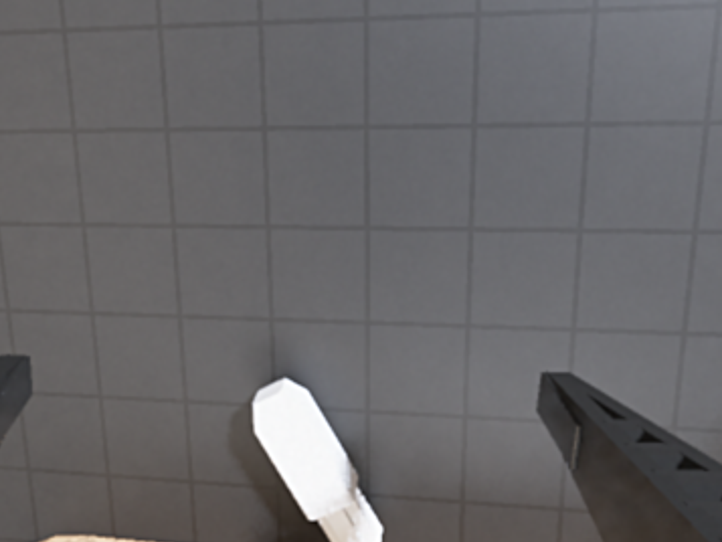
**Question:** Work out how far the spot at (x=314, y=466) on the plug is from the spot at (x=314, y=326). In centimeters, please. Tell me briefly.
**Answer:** About 3.5cm, straight-line.

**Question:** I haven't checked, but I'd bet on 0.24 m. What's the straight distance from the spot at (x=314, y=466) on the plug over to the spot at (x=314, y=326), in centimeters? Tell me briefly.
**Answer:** Somewhere around 3.5cm.

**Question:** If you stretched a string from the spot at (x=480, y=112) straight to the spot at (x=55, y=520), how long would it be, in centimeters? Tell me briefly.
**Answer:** Just about 17cm.

